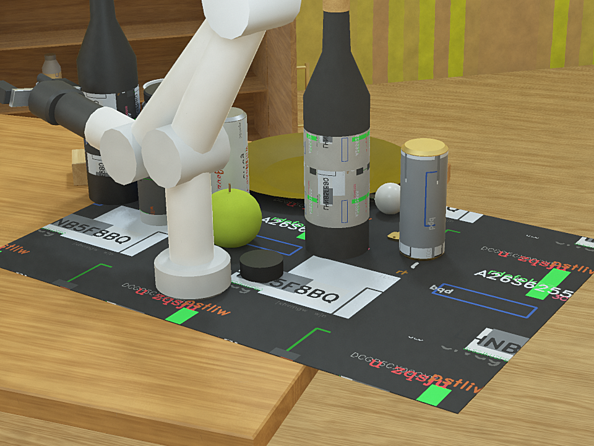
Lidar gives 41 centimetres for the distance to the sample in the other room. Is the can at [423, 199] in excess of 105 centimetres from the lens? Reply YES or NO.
YES
